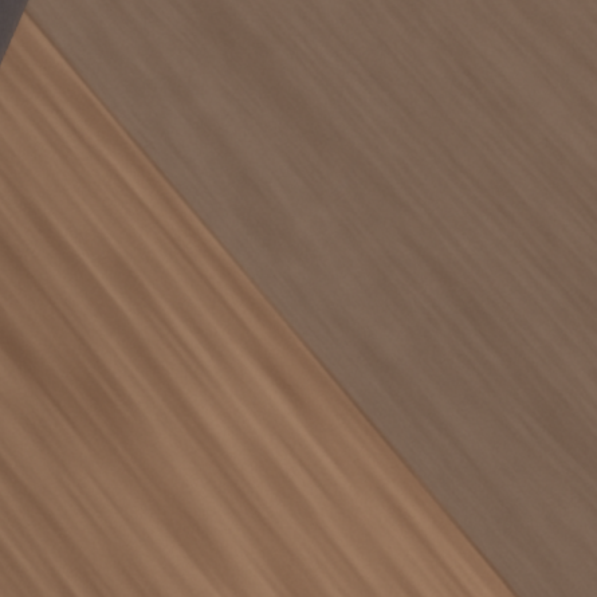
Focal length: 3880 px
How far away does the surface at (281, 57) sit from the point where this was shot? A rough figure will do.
193 cm
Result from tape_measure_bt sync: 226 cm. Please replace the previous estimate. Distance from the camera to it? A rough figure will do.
226 cm
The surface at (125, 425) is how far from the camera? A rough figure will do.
128 cm
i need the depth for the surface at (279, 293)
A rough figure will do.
218 cm
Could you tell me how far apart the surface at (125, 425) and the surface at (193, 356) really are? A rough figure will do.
3 cm
